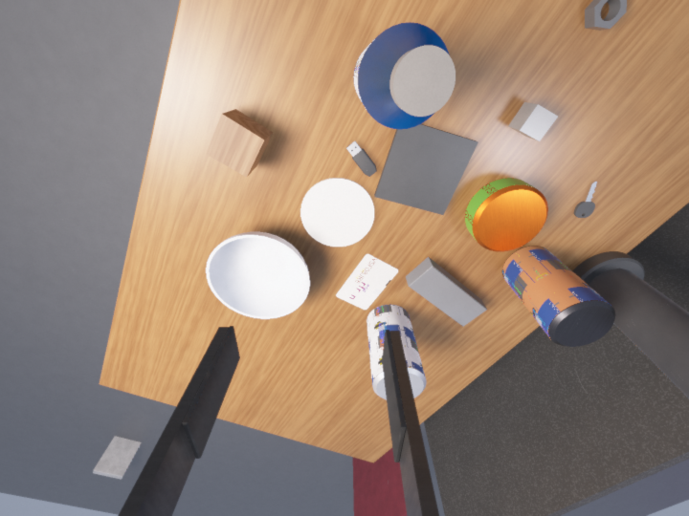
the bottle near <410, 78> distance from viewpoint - 0.147 metres
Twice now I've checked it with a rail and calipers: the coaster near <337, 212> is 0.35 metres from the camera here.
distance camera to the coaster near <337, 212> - 0.35 metres
